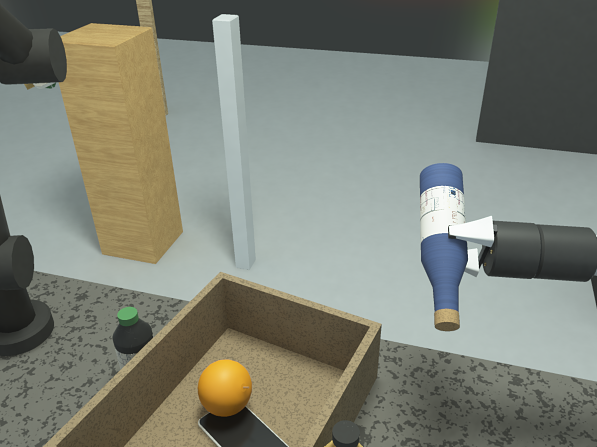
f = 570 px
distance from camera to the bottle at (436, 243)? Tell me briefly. 28.4 inches from the camera.
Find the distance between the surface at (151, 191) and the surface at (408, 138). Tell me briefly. Approximately 71.1 inches.
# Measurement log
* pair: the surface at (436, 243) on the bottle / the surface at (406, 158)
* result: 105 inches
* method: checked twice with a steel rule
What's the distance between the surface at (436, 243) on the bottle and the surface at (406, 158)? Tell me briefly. I get 105 inches.
